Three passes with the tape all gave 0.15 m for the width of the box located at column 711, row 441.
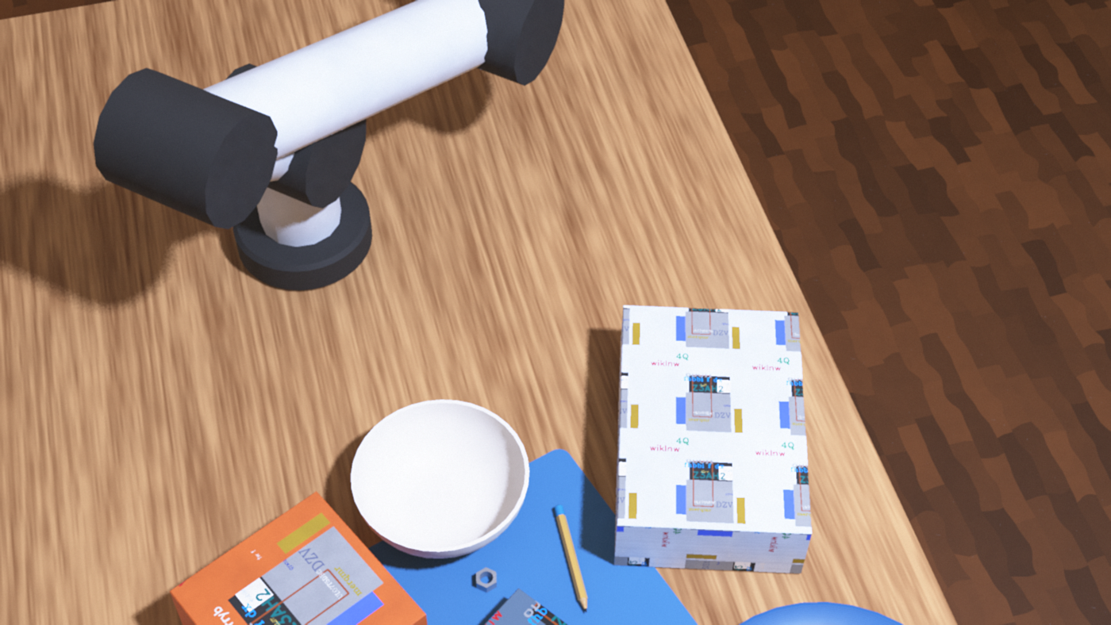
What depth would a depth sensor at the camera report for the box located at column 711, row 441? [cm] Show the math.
Real size ≈ 15.0 cm (your figure)
Endpoints: (618, 436), (805, 442)
Apparent size = √((805 − 618)² + (442 − 436)²) = 187 px
Focal length ≈ 1560 px
Depth = focal length × real size ÷ apparent size = 1560 × 15.0 ÷ 187 = 125.1 cm
